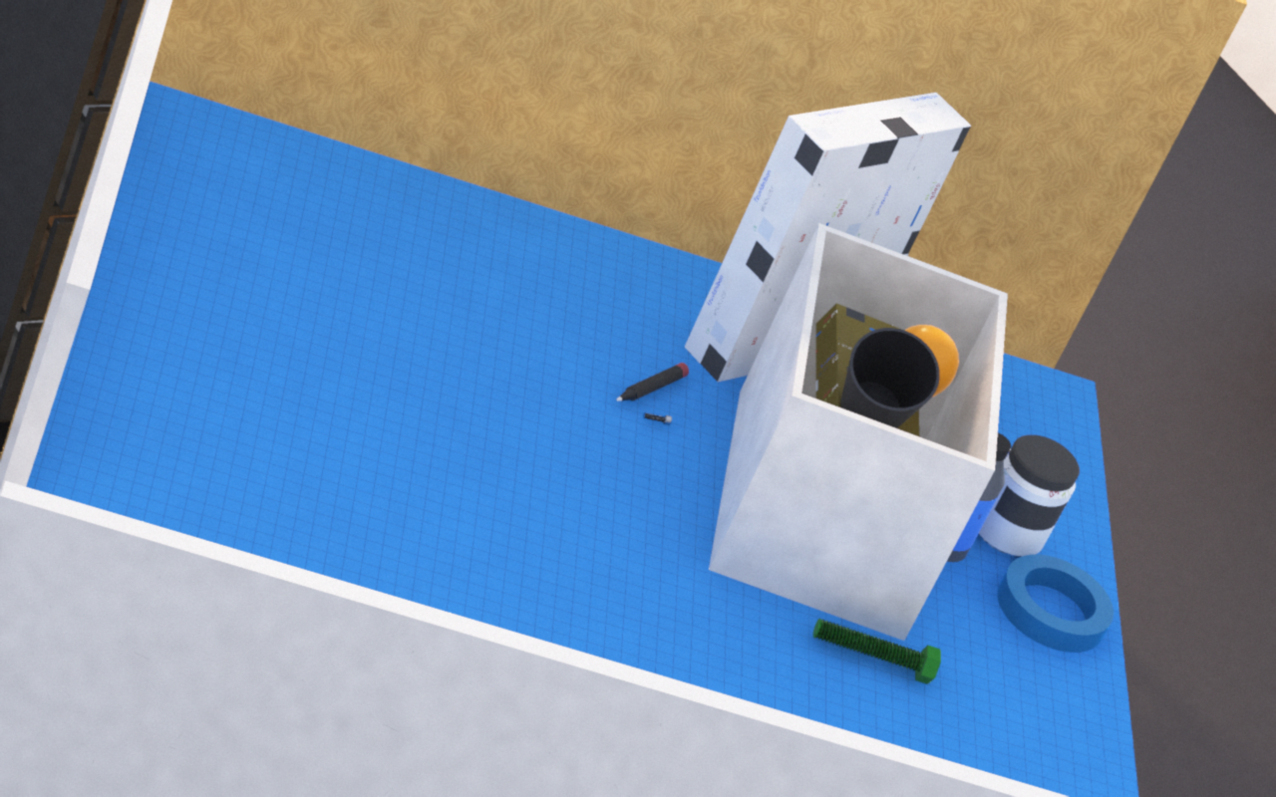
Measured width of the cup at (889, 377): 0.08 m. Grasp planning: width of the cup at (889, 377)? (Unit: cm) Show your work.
Real size ≈ 8.0 cm, as given
No estimate is needed, so the answer is 8.0 cm.
